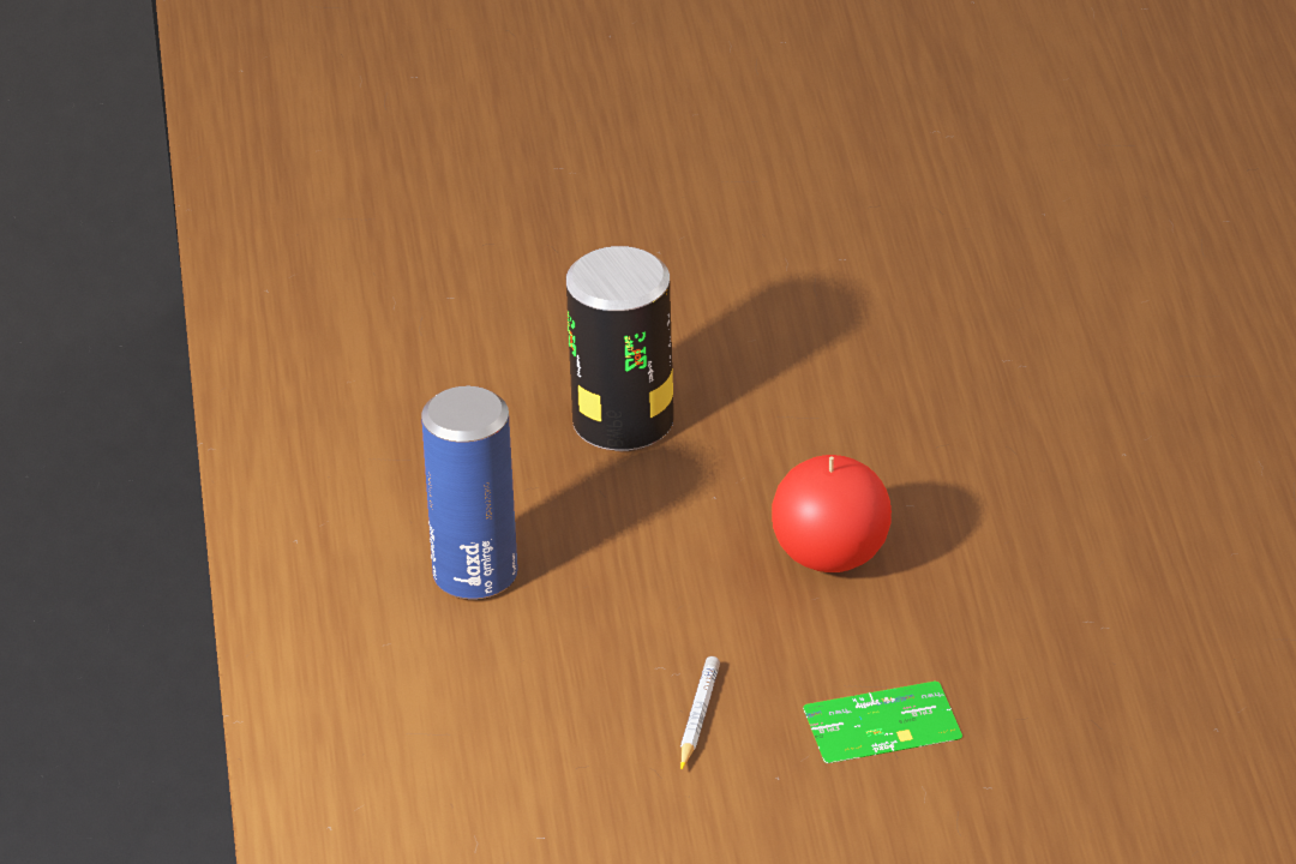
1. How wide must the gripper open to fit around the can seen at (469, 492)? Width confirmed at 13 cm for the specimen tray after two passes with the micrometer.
5 cm.
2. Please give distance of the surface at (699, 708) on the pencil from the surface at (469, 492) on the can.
19 cm.
